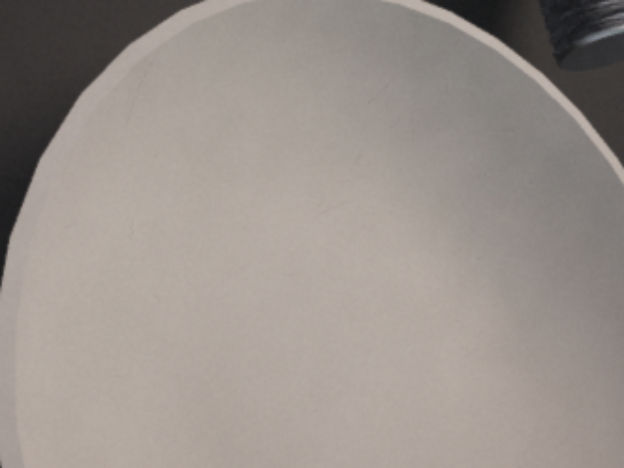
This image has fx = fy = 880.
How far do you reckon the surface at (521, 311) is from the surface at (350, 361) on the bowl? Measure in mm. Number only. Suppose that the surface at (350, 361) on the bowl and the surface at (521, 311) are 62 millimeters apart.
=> 62
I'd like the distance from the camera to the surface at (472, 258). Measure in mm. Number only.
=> 273
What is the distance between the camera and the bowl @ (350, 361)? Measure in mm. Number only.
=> 244
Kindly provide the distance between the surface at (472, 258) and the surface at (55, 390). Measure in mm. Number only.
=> 140
